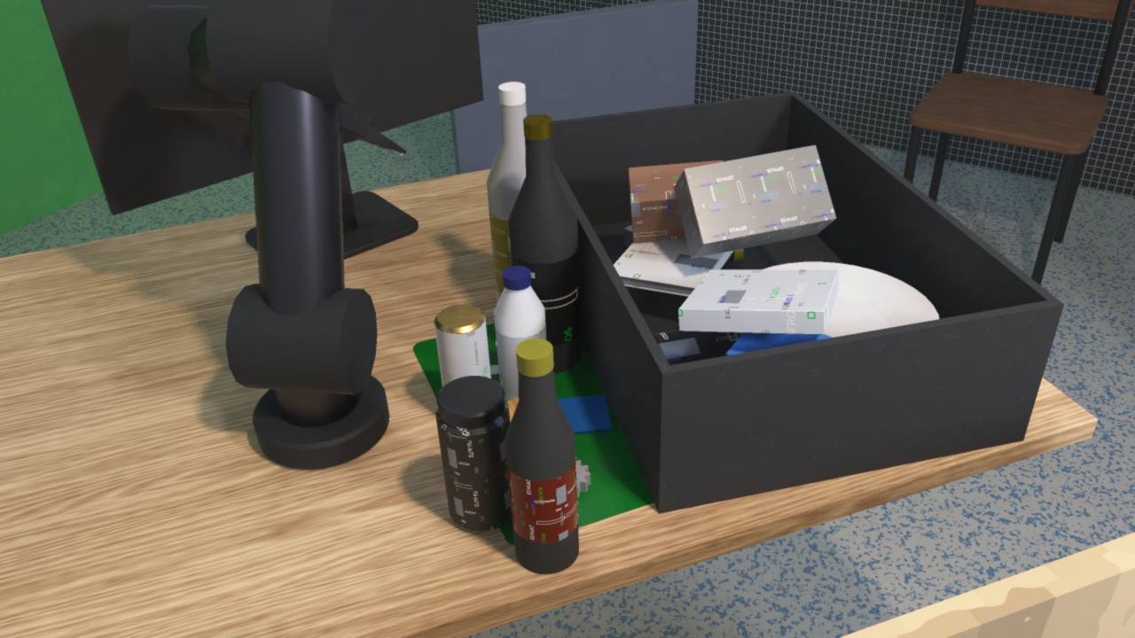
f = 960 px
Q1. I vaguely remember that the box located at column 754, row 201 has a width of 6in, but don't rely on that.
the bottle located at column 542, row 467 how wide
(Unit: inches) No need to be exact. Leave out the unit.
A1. 2

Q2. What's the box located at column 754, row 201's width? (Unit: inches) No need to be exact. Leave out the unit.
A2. 4

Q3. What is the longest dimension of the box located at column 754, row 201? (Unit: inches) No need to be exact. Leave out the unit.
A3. 7

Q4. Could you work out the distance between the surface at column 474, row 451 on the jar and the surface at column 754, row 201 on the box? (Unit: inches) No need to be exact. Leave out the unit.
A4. 19

